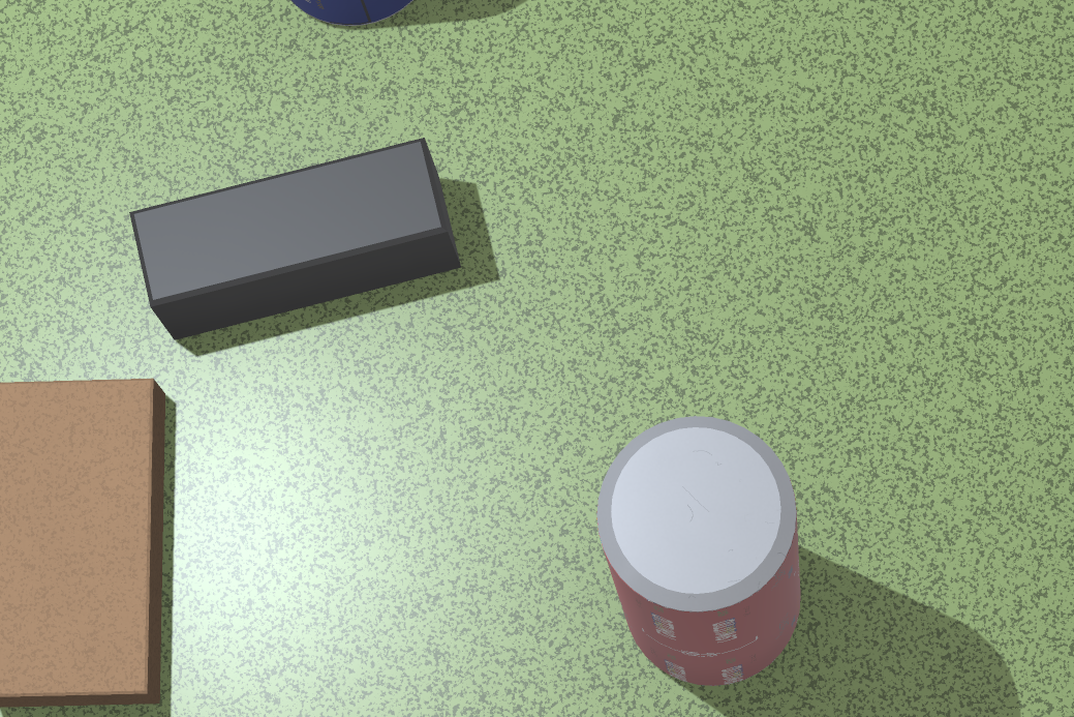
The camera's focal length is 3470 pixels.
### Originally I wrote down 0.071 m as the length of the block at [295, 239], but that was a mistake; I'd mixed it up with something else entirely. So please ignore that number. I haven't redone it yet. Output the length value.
0.093 m

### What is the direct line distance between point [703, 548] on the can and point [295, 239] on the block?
0.192 m

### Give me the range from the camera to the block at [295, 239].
1.036 m

